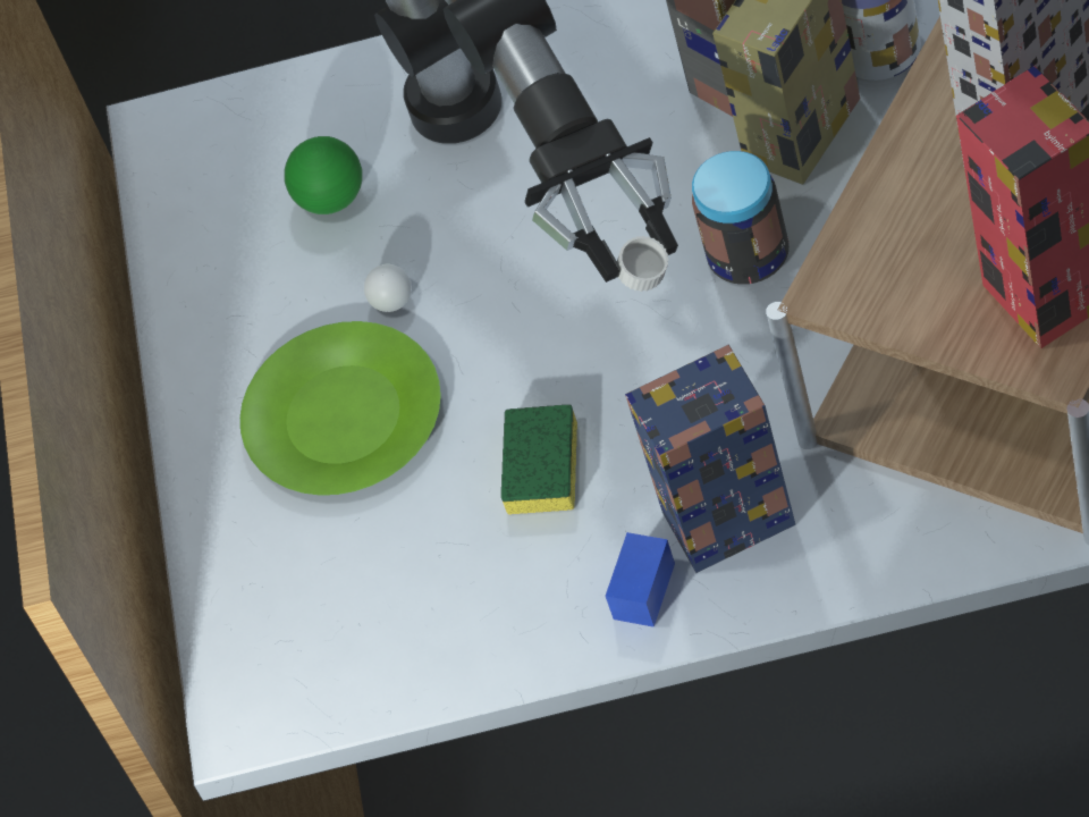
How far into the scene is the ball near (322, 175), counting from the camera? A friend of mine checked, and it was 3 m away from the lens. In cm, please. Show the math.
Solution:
Depth = 300.0 cm (from the question)
Answer: 300.0 cm
